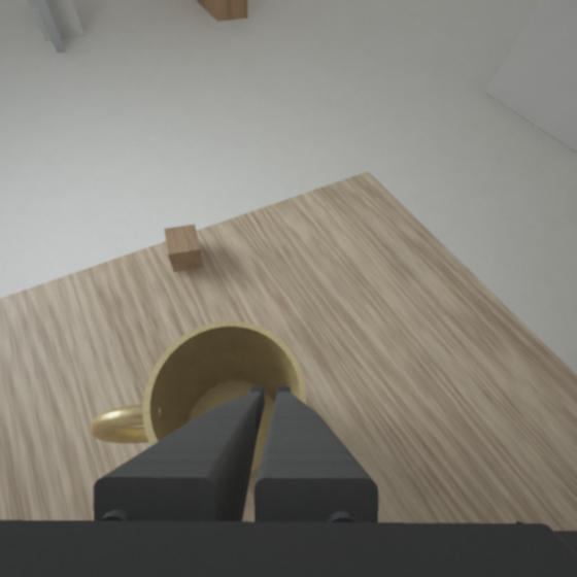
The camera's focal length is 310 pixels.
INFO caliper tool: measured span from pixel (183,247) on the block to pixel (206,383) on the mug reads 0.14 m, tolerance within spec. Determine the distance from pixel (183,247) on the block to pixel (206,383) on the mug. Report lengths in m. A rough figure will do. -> 0.14 m
